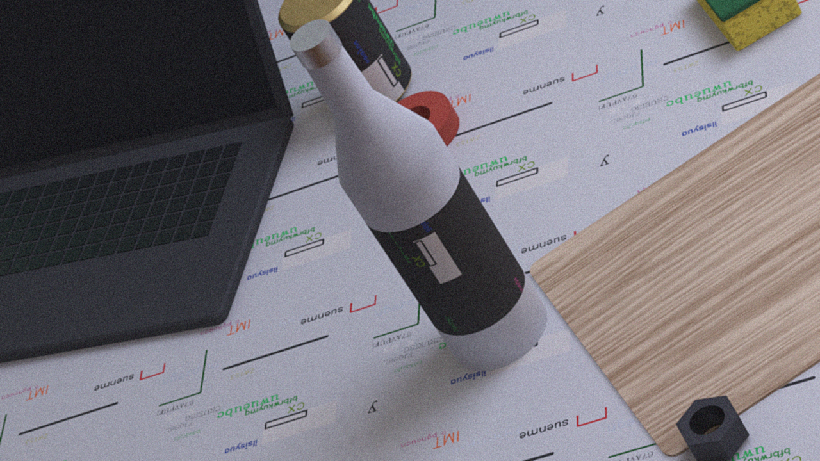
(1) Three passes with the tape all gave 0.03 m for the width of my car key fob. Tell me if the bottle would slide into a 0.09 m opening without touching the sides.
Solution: Yes.
